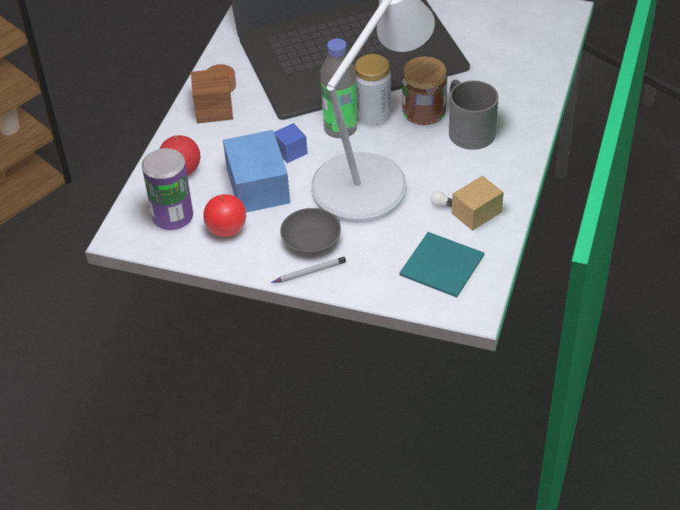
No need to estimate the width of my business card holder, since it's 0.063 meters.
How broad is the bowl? 0.09 meters
